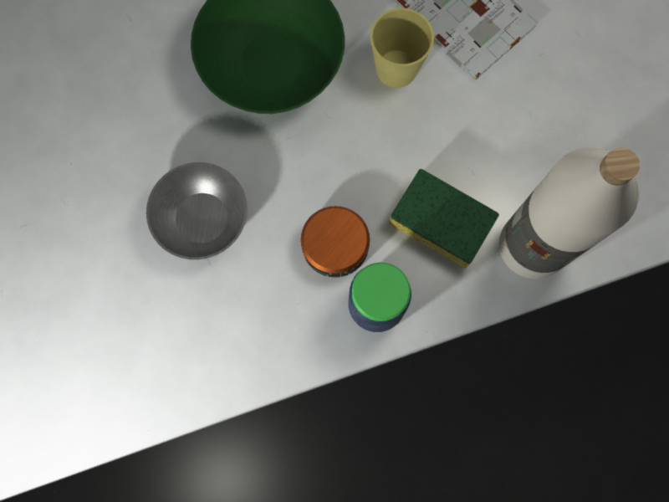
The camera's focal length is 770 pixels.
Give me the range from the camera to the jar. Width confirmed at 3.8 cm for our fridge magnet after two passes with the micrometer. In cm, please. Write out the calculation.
Actual span ≈ 6.9 cm
Opposite edges: (349, 297), (411, 297)
Span in the image = 411 - 349 = 62 px
Depth = focal length · actual span / span in the image = 770 · 6.9 / 62 = 85.7 cm
